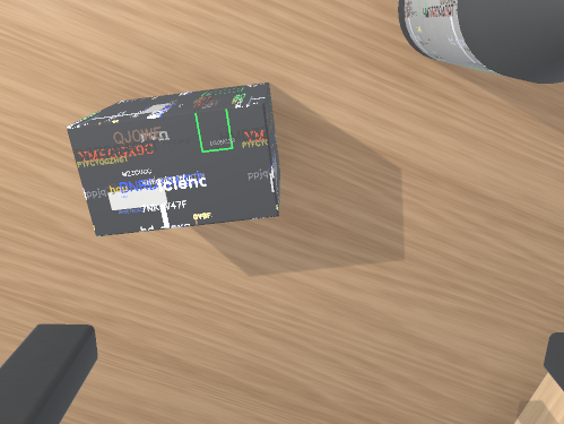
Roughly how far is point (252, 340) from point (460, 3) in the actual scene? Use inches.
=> 9.6 inches
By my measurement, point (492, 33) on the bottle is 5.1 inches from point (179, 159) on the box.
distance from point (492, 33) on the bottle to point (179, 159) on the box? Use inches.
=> 5.1 inches
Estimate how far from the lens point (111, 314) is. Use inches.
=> 13.2 inches
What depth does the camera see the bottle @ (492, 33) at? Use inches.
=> 6.3 inches
